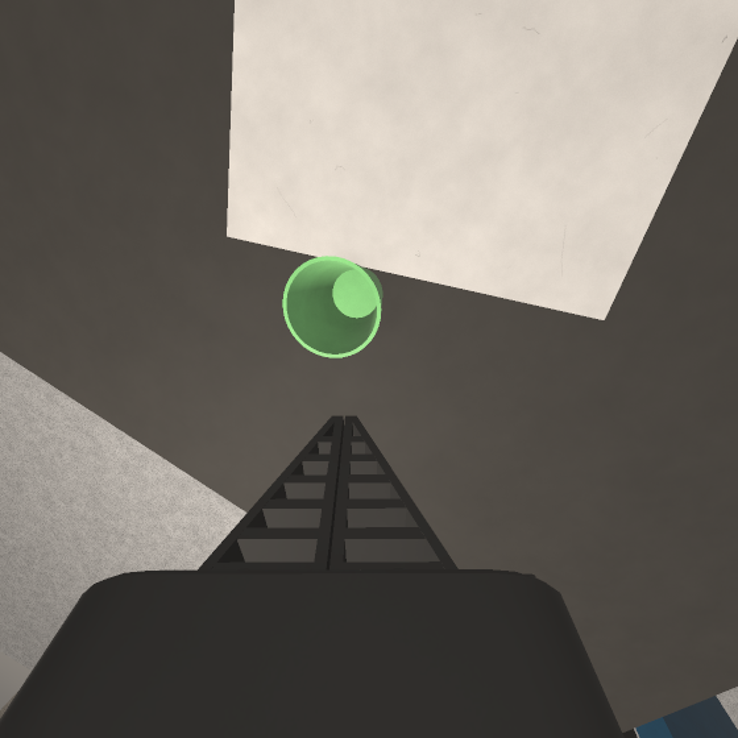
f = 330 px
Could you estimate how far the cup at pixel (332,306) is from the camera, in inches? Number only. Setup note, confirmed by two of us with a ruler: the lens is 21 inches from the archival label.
13.1
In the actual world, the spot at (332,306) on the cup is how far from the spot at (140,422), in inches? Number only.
12.7
